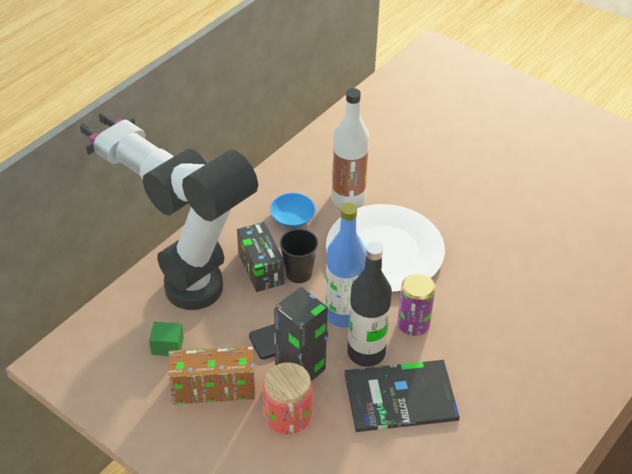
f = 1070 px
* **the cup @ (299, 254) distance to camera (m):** 2.3
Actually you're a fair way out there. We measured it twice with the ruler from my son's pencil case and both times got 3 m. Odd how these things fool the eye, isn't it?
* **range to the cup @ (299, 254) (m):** 3
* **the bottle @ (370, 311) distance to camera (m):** 2.6
